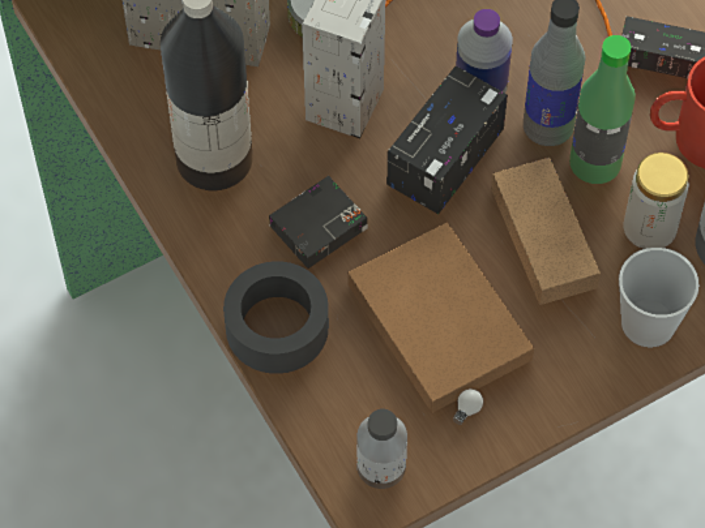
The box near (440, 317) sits 2.36 m from the camera.
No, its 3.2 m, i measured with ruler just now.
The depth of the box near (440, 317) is 3.2 m.
